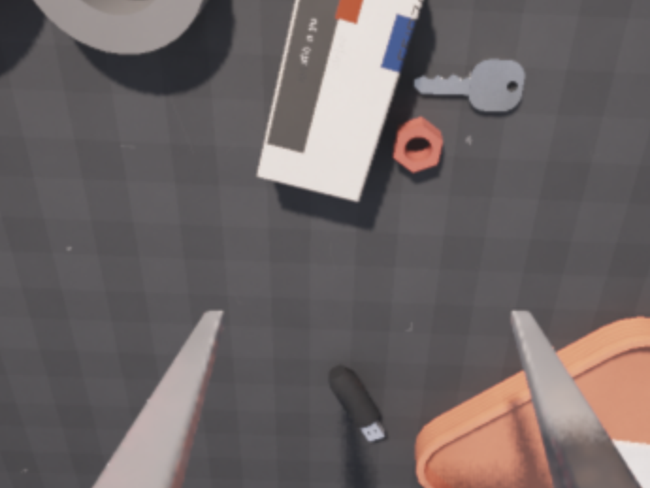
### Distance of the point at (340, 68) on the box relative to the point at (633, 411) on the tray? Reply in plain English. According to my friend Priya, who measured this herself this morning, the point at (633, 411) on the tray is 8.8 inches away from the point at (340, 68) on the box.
8.8 inches

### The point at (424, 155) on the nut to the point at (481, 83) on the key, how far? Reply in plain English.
It comes to 1.3 inches.

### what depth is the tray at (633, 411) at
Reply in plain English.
12.5 inches from the camera.

